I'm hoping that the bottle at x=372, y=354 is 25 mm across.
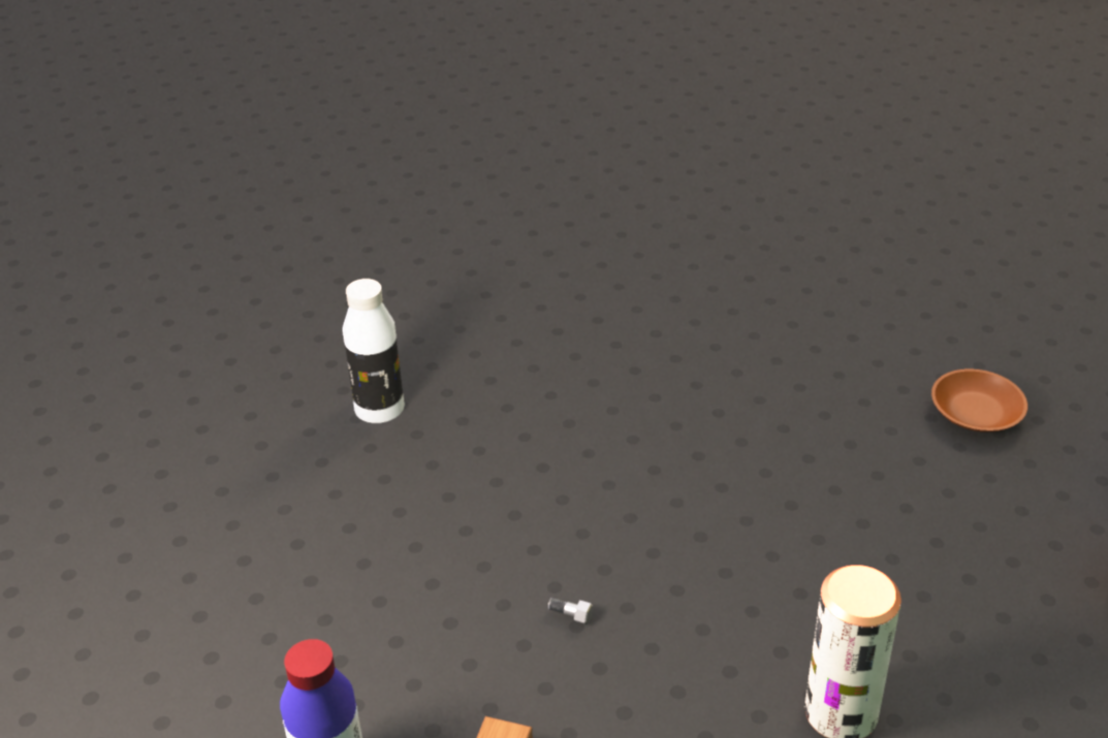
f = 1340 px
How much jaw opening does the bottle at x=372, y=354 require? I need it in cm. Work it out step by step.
Distance from the camera ≈ 119.1 cm
Opposite edges: (346, 354), (397, 347)
Apparent size = √((397 − 346)² + (354 − 347)²) = 51 px
True size = distance from the camera × apparent size / focal length = 119.1 × 51 / 1340 = 4.5 cm
